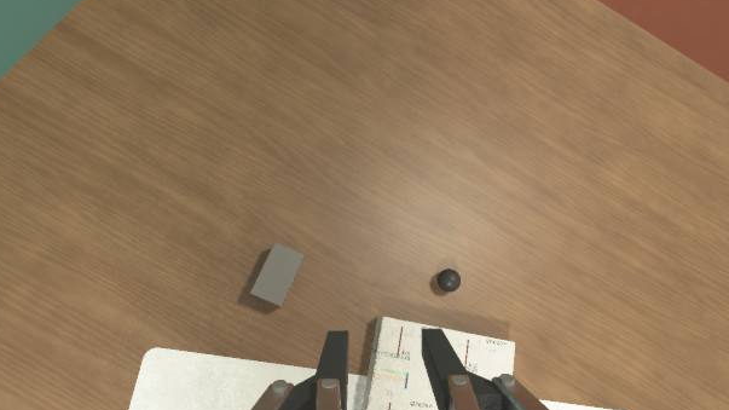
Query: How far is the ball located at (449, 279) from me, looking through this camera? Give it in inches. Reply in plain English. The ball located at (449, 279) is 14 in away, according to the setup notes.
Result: Based on your figure, 14 in.
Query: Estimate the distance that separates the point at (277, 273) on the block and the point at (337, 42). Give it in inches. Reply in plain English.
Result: I get 9.5 in.
